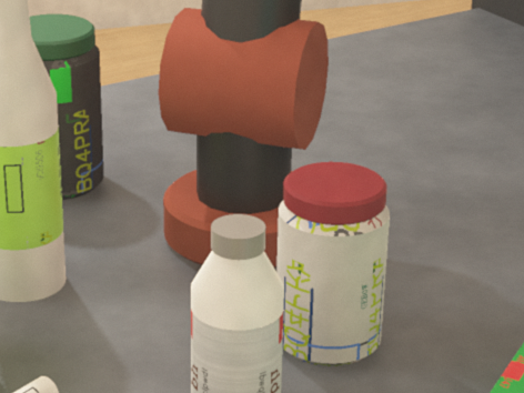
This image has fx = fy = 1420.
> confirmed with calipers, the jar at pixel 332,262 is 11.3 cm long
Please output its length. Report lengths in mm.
113
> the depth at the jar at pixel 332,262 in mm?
760
